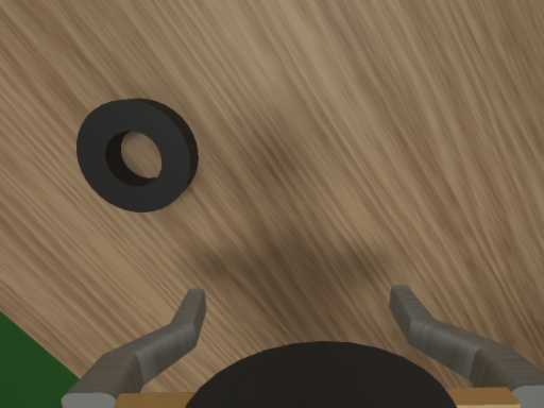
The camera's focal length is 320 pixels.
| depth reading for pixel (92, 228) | 8.7 inches |
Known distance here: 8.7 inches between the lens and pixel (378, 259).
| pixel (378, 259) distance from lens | 8.7 inches |
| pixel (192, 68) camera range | 7.2 inches |
